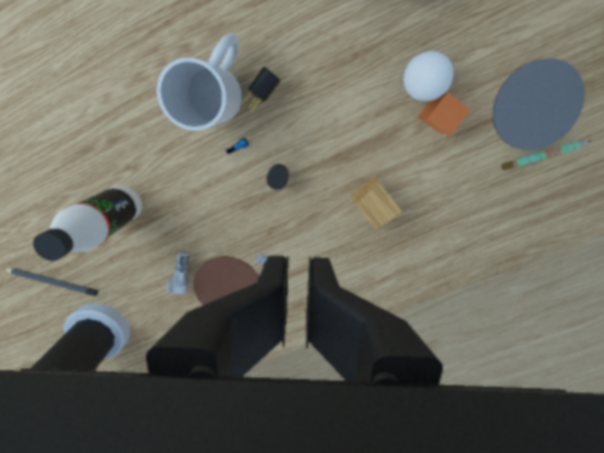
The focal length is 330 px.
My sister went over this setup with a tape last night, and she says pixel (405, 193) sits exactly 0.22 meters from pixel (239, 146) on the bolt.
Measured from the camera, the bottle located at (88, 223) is 0.339 meters away.
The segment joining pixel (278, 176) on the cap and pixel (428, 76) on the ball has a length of 0.192 meters.
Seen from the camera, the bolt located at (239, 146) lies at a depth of 0.395 meters.
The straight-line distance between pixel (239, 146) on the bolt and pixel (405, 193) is 0.22 meters.
